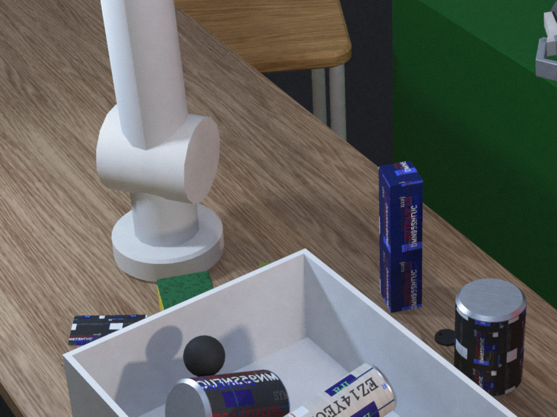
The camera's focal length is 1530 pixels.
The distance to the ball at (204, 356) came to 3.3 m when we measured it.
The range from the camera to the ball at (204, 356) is 3.3 m.
